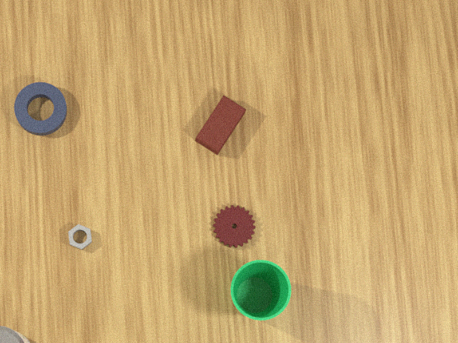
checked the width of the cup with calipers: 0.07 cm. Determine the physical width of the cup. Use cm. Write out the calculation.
0.07 cm can't be right, so I'll go by the picture.
Depth ≈ 160.8 cm
Endpoints: (231, 290), (291, 290)
Span in the image = 291 − 231 = 60 px
Focal length ≈ 1440 px
Physical span = depth × span in the image ÷ focal length = 160.8 × 60 ÷ 1440 = 6.7 cm
